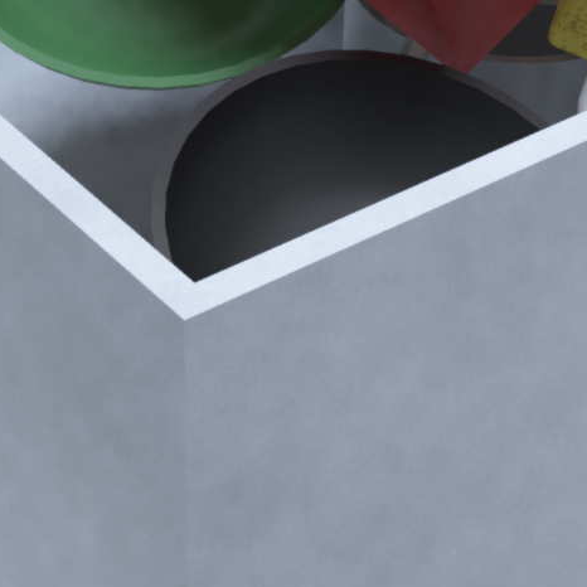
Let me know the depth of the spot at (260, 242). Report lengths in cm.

About 60.8 centimetres.

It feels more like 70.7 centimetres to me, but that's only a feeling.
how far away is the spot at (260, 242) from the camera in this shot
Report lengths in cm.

About 60.8 centimetres.

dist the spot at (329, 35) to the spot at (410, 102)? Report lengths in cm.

About 19.8 centimetres.

